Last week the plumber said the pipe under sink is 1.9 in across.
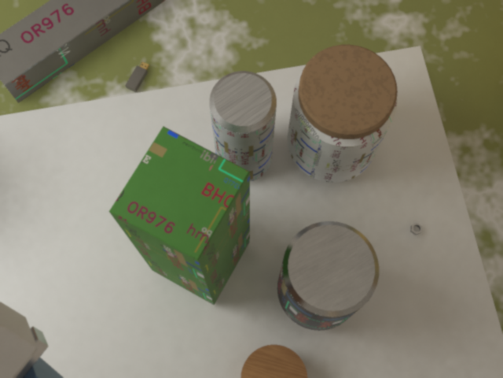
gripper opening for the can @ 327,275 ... 2.9 in.
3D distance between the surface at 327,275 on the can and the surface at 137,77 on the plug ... 11.5 in.
